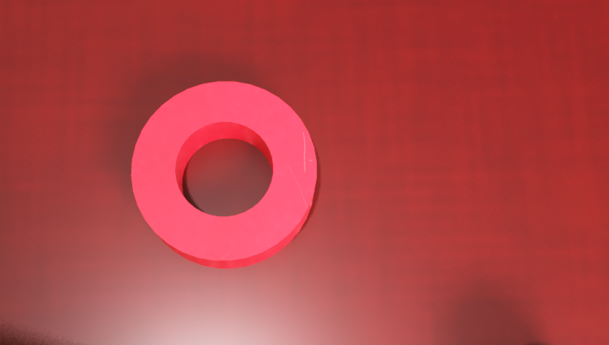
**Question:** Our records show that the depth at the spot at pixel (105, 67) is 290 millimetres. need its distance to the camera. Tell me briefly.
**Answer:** The depth is 290 millimetres.

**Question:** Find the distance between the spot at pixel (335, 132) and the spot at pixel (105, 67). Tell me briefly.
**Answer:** It comes to 85 millimetres.

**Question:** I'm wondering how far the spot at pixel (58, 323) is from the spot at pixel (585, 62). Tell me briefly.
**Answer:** I get 205 millimetres.

